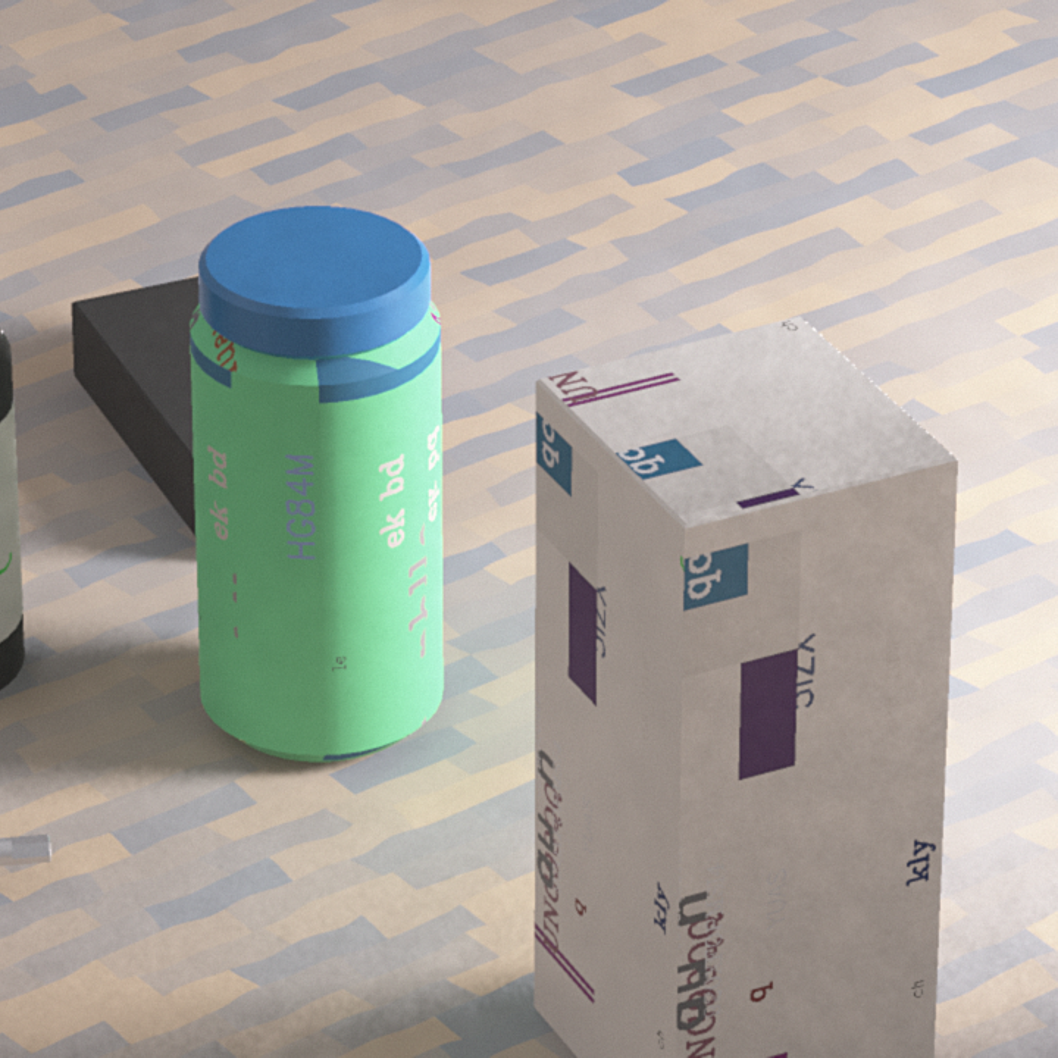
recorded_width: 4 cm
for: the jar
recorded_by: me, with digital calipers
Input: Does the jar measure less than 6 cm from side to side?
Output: yes
